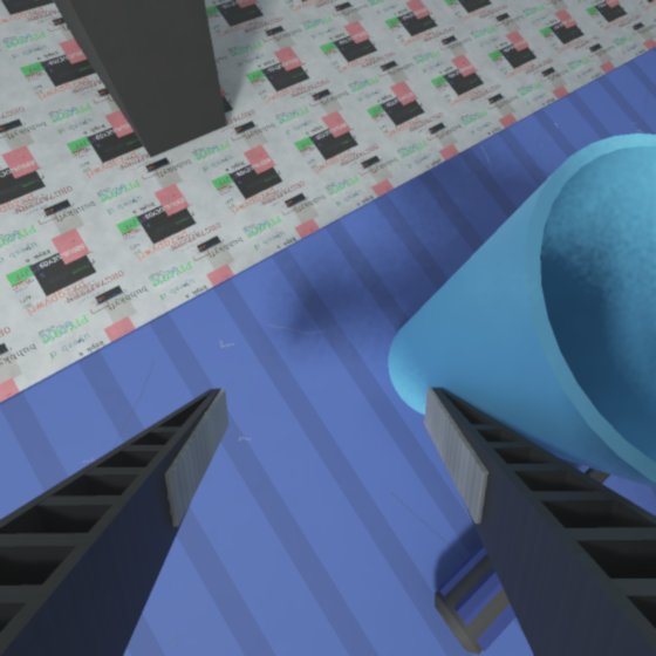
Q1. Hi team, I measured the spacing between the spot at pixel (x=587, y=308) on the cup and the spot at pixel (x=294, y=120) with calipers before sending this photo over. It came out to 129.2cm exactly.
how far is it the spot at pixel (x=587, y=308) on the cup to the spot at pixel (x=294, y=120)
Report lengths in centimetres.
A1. No need to estimate: it's 129.2cm.

